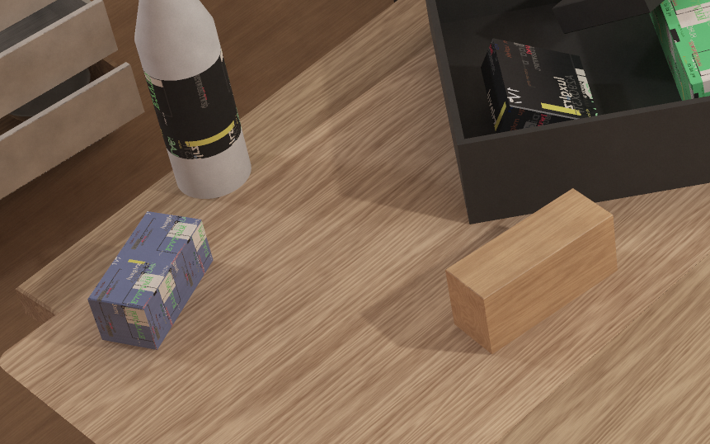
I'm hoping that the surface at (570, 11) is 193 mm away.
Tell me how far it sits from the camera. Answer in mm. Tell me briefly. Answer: Maybe 1326 mm.
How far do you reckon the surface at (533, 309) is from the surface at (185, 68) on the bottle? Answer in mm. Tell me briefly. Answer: 310 mm
